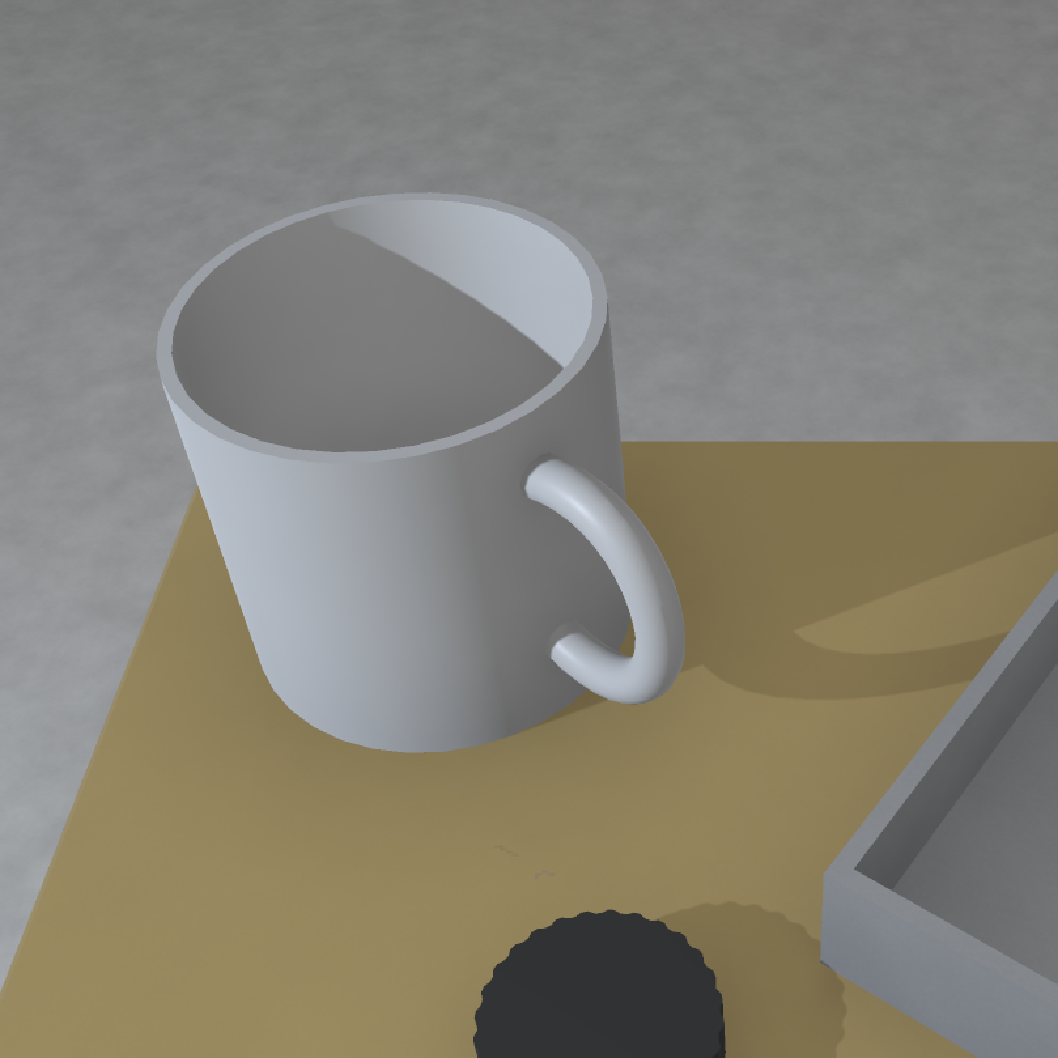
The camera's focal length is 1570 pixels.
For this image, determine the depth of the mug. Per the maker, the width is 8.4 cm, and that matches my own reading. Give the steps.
Actual span = 8.4 cm (your figure)
Edge pixels: (211, 522), (617, 421)
Apparent span = √((617 − 211)² + (522 − 421)²) = 418 px
Depth = focal length × actual span ÷ apparent span = 1570 × 8.4 ÷ 418 = 31.6 cm
